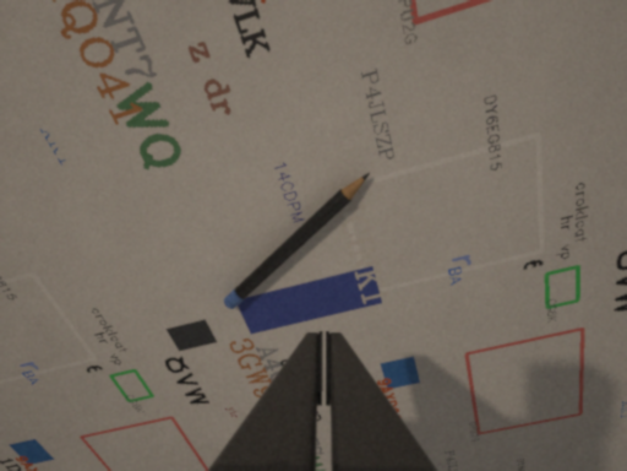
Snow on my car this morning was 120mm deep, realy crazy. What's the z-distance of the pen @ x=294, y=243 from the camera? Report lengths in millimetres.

189

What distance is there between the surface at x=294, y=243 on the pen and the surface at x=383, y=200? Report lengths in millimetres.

46

